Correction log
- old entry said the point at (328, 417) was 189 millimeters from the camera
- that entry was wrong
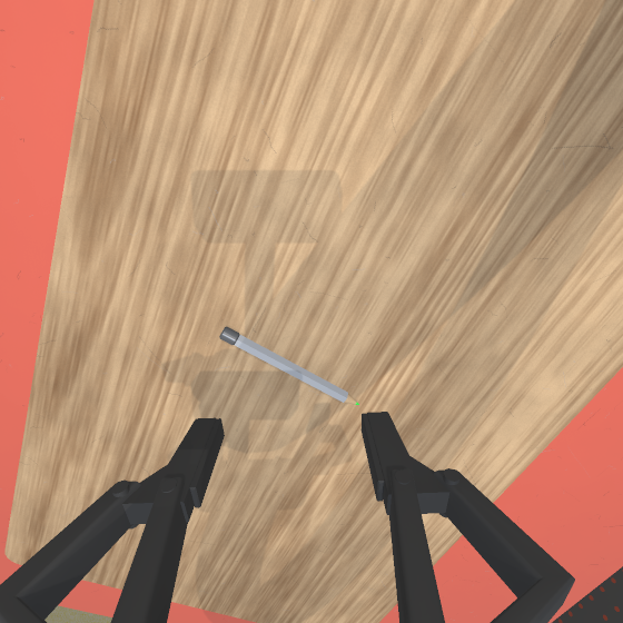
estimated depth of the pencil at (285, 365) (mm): 203
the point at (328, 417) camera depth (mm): 229
